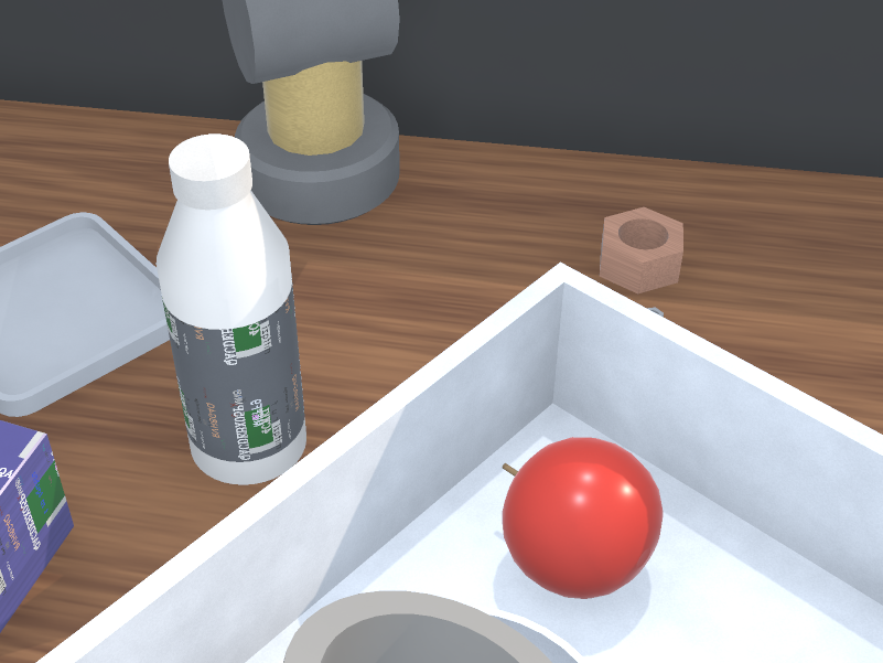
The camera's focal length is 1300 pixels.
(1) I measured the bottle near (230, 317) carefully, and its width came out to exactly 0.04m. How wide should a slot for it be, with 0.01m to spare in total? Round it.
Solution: 0.05m
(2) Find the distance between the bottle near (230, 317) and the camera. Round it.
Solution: 0.4m
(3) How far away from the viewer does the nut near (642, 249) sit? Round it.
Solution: 0.5m
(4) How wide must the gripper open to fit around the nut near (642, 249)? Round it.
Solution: 0.03m
